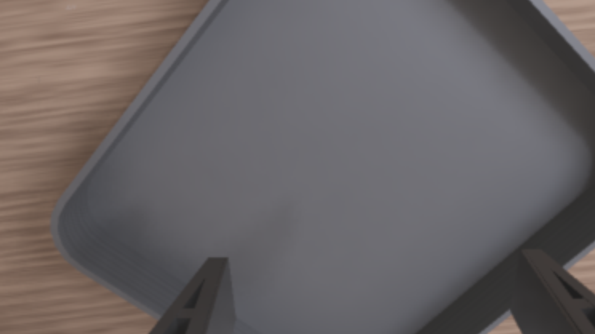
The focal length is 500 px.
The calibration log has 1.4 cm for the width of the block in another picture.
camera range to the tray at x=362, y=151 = 22.6 cm
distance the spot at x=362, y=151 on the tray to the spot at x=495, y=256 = 9 cm
